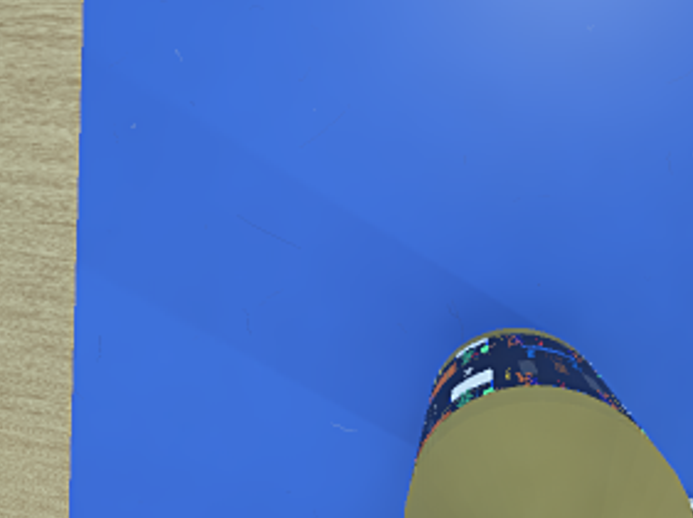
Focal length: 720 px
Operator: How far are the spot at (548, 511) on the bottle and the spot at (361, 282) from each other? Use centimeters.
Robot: 16.6
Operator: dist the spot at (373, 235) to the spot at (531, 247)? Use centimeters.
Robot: 6.3
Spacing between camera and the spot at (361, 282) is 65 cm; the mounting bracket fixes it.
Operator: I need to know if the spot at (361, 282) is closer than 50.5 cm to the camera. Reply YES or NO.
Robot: NO.
